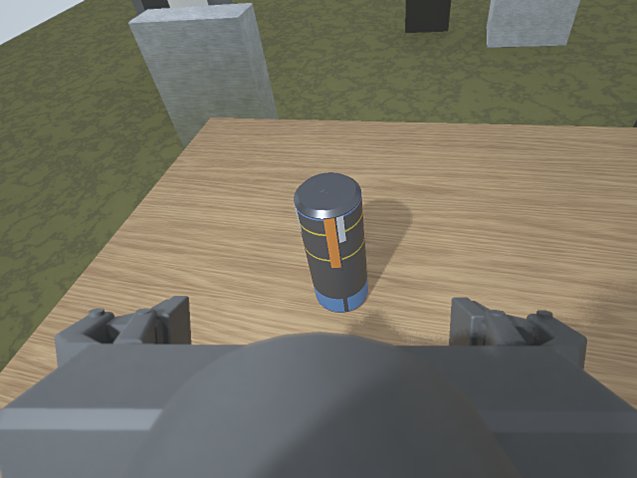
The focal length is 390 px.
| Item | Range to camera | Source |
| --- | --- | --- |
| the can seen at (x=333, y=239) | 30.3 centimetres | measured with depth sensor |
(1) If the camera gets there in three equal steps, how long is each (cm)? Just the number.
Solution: 10.1
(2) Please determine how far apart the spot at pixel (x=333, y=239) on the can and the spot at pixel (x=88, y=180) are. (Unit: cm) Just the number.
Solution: 224.9
